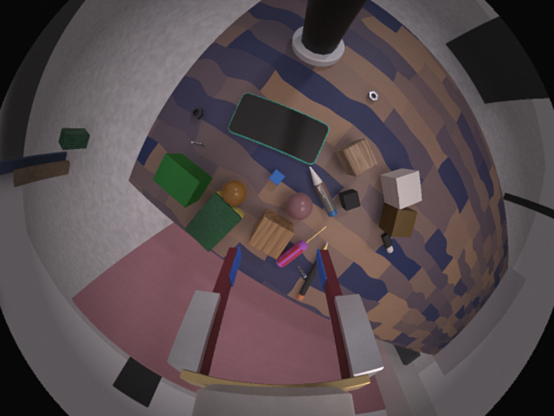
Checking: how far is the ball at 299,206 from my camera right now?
About 26 cm.
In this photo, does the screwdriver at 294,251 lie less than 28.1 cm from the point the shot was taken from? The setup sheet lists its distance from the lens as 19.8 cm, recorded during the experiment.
yep
